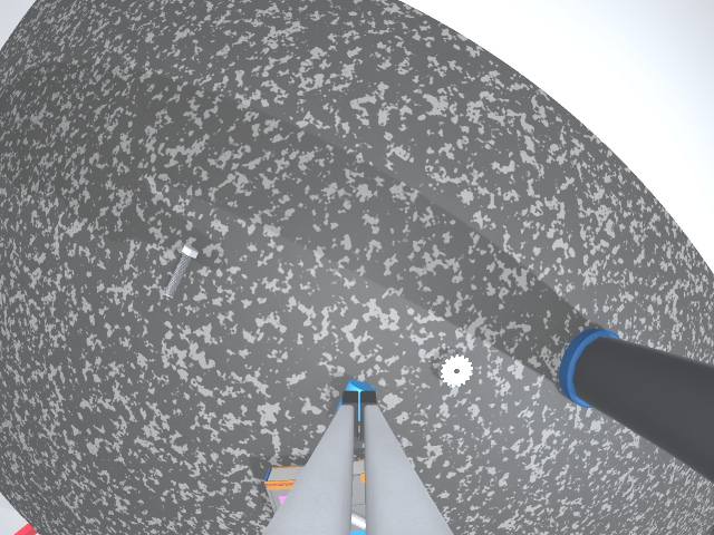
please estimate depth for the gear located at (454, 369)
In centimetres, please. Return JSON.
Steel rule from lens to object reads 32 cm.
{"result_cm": 32}

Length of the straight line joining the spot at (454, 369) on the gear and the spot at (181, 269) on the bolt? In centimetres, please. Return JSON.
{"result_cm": 28}

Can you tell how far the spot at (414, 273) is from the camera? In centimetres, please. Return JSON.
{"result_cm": 33}

